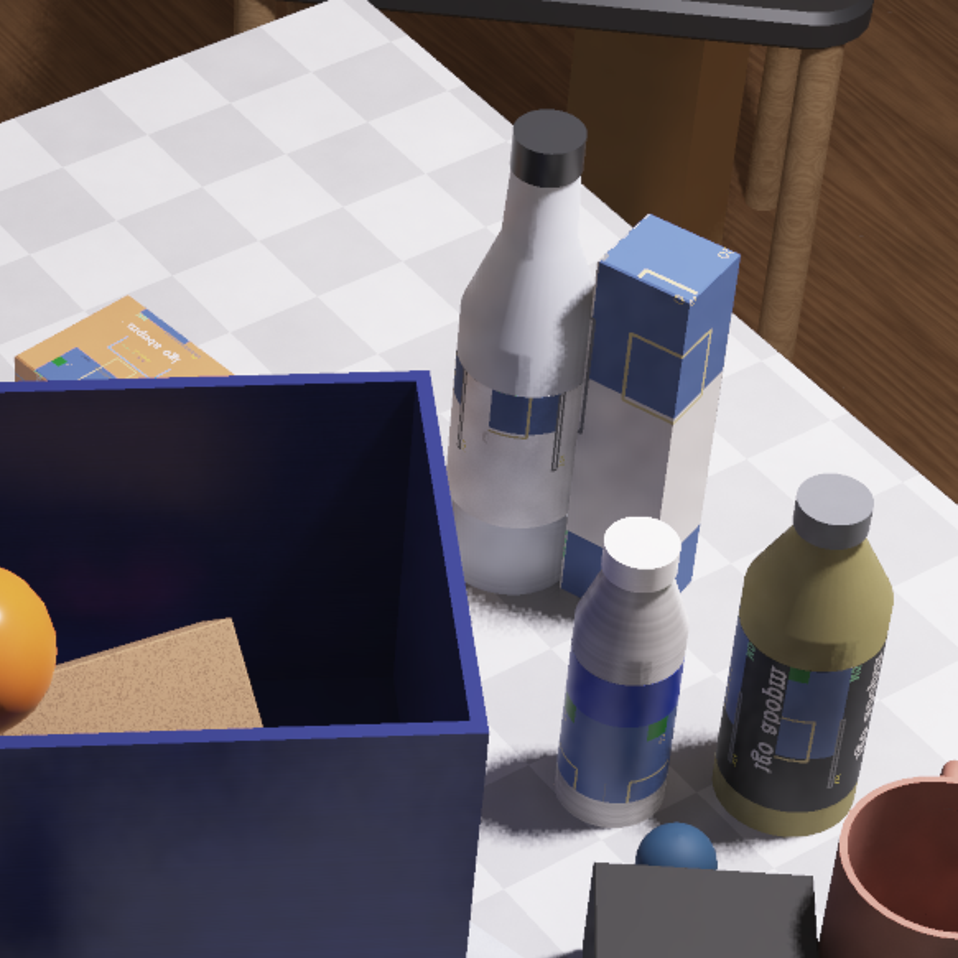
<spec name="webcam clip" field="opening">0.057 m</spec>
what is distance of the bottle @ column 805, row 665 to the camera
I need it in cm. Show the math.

Physical size ≈ 5.8 cm
Endpoints: (734, 641), (879, 668)
Apparent size = √((879 − 734)² + (668 − 641)²) = 147 px
Focal length ≈ 3760 px
Distance from the camera = focal length × physical size ÷ apparent size = 3760 × 5.8 ÷ 147 = 148.4 cm
